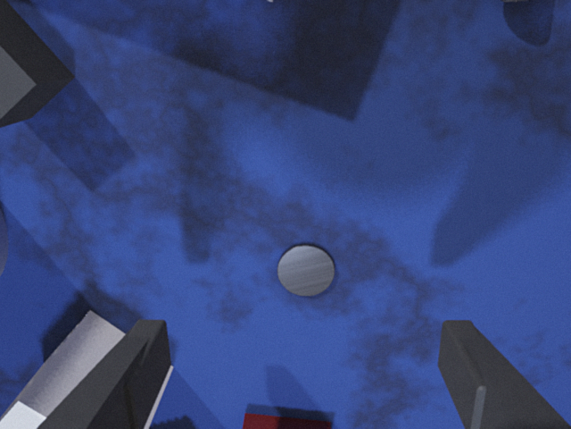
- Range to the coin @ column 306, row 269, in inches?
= 5.9
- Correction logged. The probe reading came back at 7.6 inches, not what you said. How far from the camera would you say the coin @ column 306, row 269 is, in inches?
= 7.6
